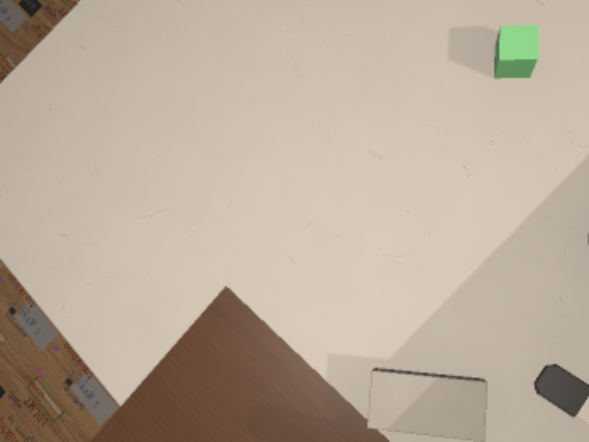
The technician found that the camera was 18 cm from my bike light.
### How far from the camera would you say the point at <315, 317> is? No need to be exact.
43 cm.

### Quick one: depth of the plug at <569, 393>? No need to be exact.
35 cm.

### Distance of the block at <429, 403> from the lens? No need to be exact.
36 cm.

